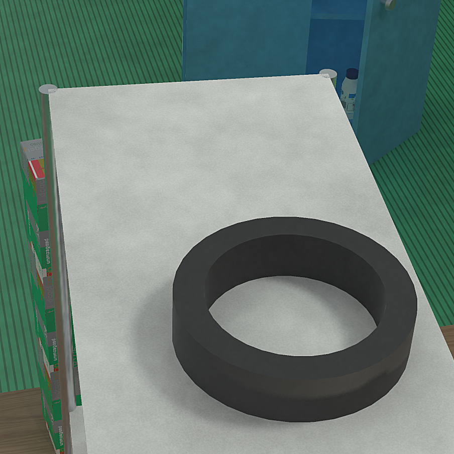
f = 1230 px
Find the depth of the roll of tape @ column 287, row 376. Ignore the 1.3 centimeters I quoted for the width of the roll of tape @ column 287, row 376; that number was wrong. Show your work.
Actual size ~ 9.9 cm
Edge pixels: (172, 319), (415, 319)
Size in the image = 415 - 172 = 243 px
Distance = focal length * actual size / size in the image = 1230 * 9.9 / 243 = 50.1 cm
